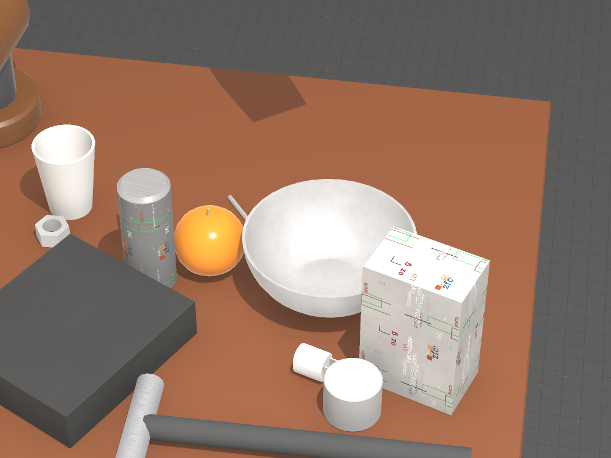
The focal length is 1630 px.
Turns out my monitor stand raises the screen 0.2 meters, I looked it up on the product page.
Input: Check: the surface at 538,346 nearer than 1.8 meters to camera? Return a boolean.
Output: false
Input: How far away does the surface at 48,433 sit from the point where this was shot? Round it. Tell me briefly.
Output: I'd say 1.5 meters.
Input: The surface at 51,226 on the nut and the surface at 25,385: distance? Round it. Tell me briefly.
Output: They're about 0.3 meters apart.
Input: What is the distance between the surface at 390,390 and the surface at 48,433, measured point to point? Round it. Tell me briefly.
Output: Estimated: 0.3 meters.
